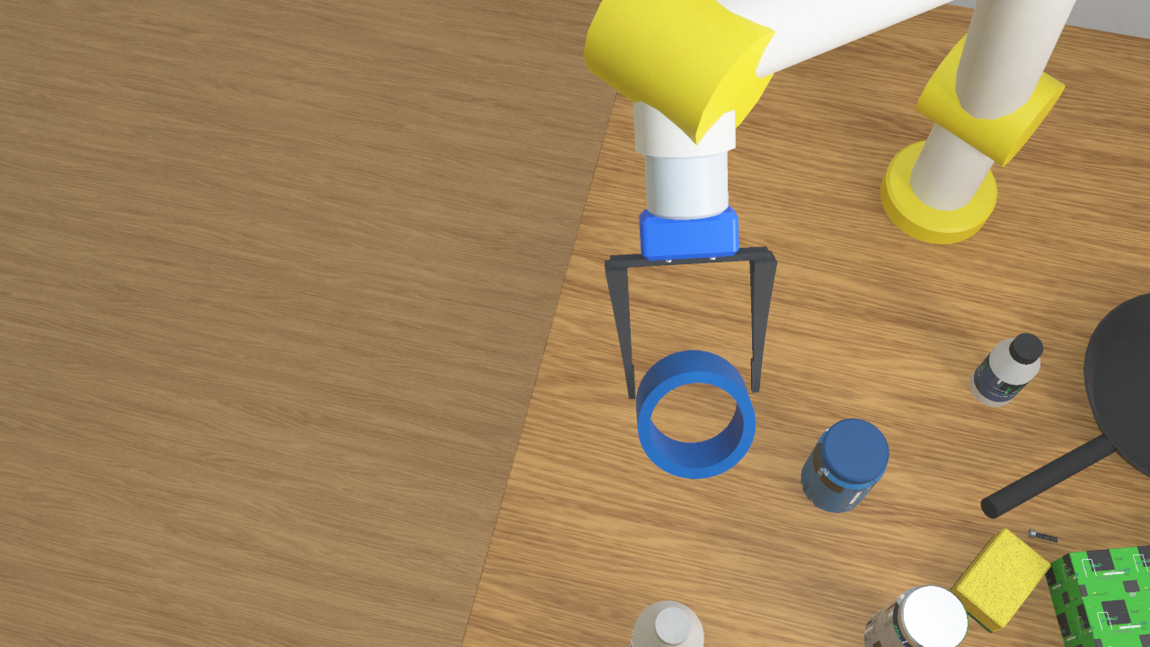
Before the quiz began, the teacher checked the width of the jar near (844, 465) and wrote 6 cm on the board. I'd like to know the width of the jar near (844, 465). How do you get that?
Physical size = 6.0 cm (your figure)
So the width is 6.0 cm.
